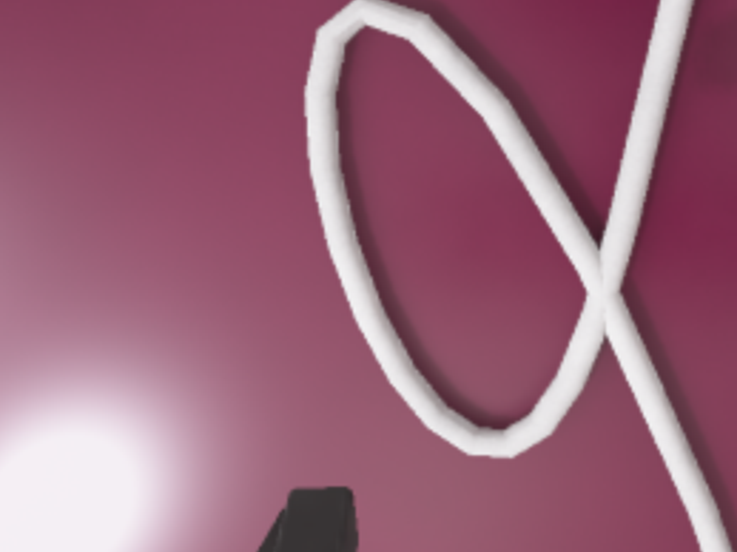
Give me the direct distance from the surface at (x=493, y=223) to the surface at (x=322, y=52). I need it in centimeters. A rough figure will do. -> 4 cm
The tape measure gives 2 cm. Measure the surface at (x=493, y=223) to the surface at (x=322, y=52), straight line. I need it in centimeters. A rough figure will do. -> 2 cm
